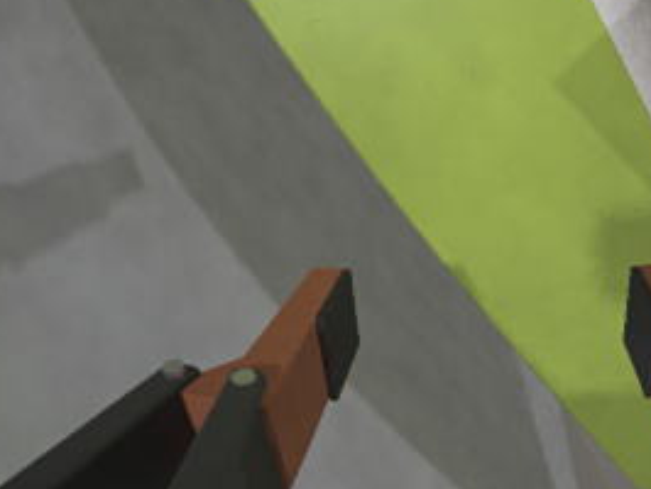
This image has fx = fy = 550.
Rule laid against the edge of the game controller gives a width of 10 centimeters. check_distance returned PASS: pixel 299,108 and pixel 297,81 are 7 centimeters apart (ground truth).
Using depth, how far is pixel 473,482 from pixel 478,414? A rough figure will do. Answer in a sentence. The segment joining pixel 473,482 and pixel 478,414 has a length of 12 centimeters.
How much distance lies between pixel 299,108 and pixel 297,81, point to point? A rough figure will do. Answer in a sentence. Taking depth into account, pixel 299,108 and pixel 297,81 are 7 centimeters apart.
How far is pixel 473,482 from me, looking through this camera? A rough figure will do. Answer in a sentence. Pixel 473,482 sits 49 centimeters from the camera.
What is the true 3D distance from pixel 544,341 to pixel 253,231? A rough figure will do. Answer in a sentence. A straight line from pixel 544,341 to pixel 253,231 would be 29 centimeters long.
